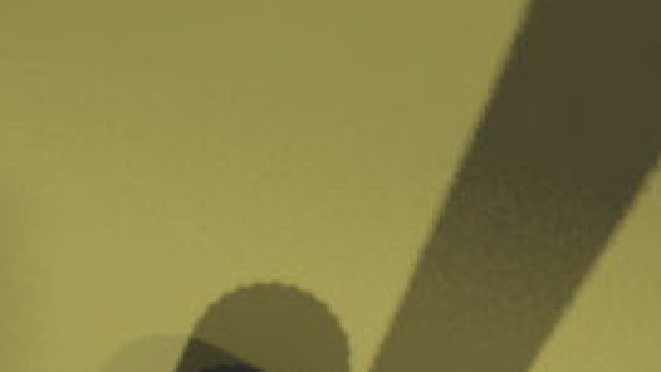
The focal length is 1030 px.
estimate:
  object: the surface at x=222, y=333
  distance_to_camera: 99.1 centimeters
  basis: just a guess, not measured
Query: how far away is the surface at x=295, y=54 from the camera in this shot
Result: Around 13.1 centimeters
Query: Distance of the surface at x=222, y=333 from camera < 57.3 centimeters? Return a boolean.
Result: True
